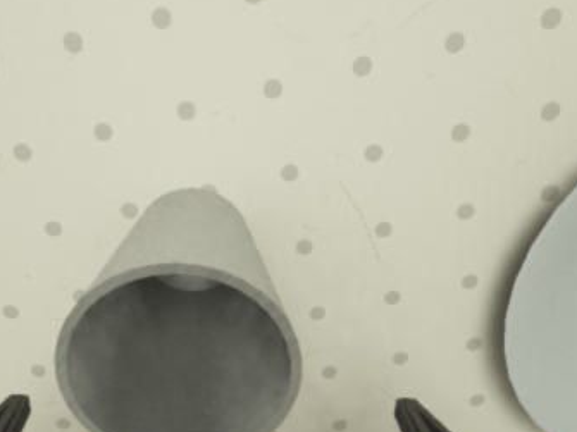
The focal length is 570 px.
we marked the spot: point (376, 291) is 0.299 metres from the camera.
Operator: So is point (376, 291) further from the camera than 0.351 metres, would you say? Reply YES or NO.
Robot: NO.
